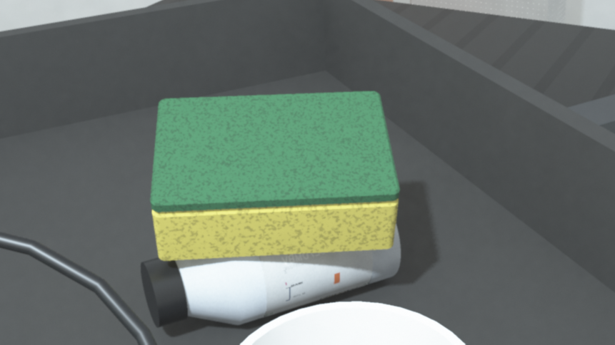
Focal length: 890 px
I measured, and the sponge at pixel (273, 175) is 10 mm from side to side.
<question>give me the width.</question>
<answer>About 10.2 cm, going by the photo. Is 10 mm a typo?</answer>
